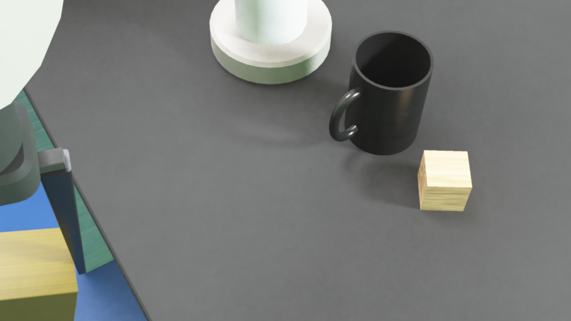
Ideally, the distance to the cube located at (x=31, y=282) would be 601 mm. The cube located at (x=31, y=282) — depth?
Close to 493 mm.

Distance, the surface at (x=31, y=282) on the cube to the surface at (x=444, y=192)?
About 408 mm.

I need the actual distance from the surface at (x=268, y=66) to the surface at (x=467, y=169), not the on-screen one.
Approximately 242 mm.

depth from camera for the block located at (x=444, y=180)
742 mm, roughly.

